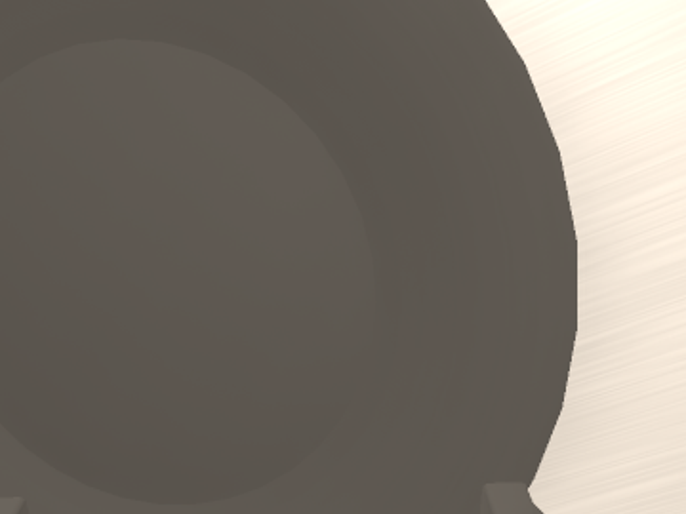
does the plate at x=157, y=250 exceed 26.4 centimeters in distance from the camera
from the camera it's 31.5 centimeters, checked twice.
yep
